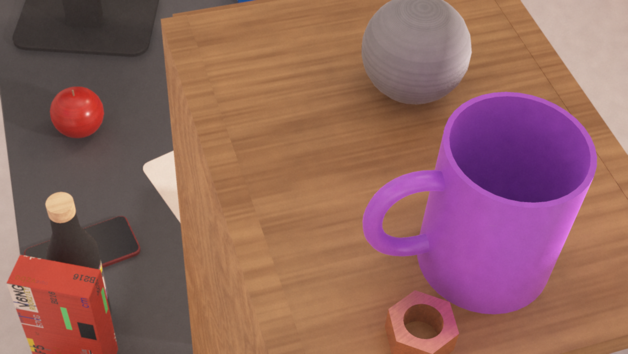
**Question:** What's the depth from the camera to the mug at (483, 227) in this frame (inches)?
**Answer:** ~17.3 in

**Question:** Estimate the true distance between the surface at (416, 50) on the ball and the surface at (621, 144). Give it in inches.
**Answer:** ~85.2 in

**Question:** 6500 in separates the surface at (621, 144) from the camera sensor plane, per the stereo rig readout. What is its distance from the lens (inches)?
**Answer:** I think there's been a mix-up: it looks like 100.6 in, not 6500 in.

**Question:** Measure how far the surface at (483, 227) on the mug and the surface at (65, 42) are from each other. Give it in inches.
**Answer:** ~47.1 in

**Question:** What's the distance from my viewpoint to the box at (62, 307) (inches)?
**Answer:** ~40.8 in

